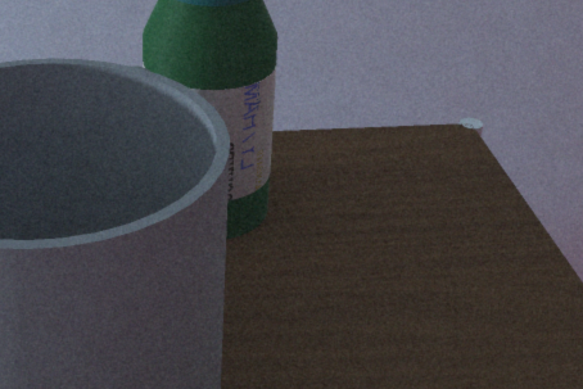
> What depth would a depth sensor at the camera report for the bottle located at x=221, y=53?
31.8cm
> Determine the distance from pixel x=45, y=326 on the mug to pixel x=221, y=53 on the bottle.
12.6cm
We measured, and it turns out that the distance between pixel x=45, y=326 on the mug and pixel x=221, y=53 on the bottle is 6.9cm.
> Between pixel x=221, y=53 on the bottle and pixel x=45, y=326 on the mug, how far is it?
6.9cm
